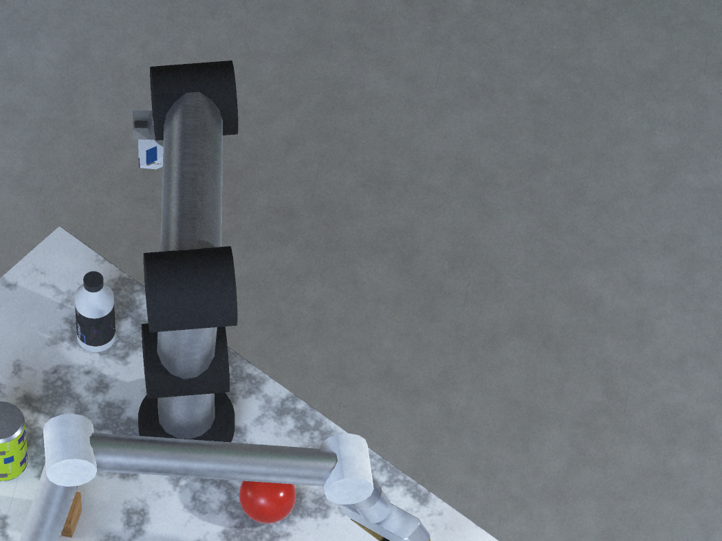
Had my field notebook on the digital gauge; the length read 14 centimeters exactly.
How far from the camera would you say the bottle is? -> About 524 centimeters
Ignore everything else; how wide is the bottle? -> About 6 centimeters
